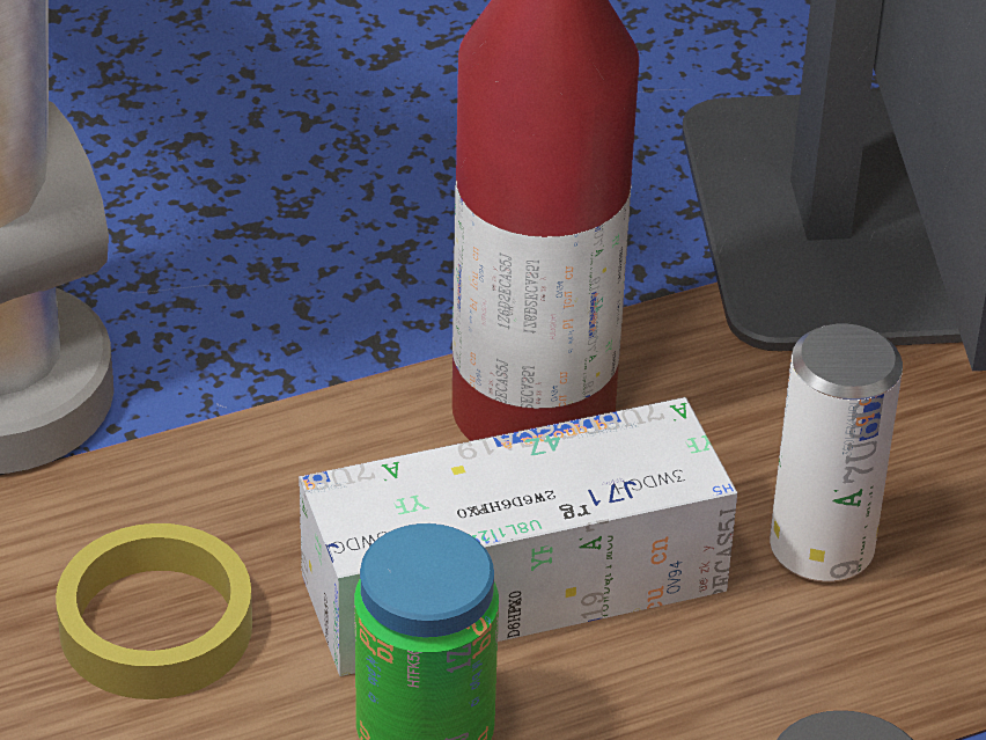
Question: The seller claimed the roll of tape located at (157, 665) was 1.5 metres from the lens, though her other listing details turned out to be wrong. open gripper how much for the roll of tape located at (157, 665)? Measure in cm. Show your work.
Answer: Distance ≈ 145.2 cm
Endpoints: (57, 620), (251, 602)
Size in pixels = √((251 - 57)² + (620 - 602)²) = 195 px
Focal length ≈ 2980 px
Actual size = distance × size in pixels / focal length = 145.2 × 195 / 2980 = 9.5 cm
